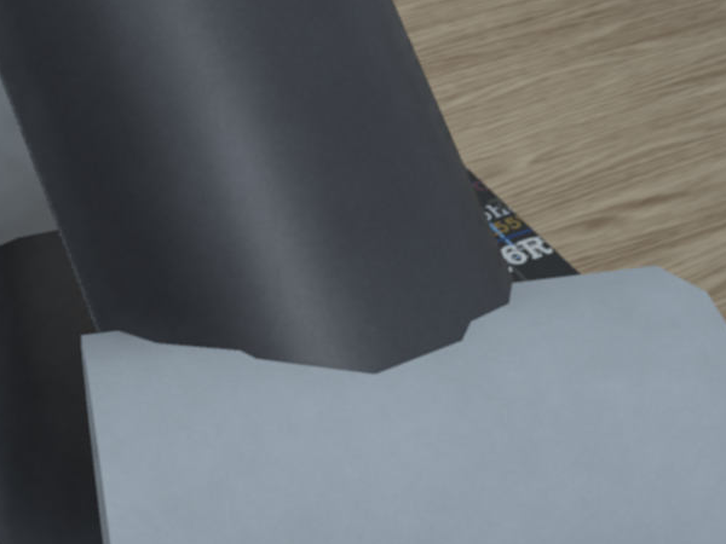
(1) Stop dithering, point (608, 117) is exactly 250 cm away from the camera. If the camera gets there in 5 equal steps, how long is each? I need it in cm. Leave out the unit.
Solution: 50
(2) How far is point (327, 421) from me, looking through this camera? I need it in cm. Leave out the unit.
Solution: 24.2
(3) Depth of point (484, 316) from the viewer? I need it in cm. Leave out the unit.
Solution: 26.6
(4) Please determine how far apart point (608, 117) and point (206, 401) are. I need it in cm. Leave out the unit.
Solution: 231.1
